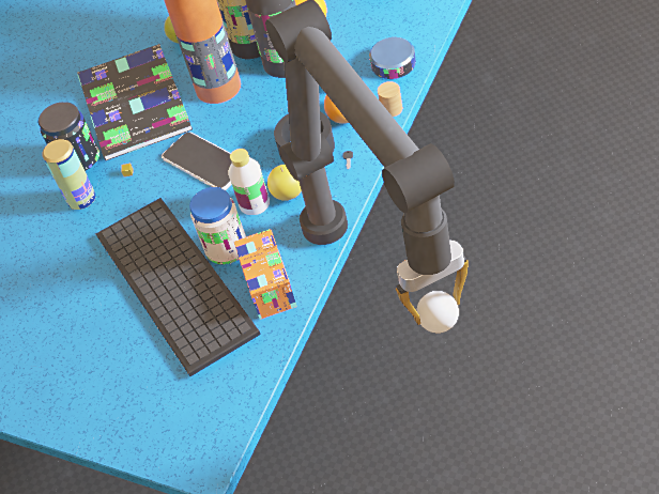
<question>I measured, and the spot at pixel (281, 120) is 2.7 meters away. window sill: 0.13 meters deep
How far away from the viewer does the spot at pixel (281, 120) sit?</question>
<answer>2.7 meters</answer>
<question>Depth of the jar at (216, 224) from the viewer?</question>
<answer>around 2.43 meters</answer>
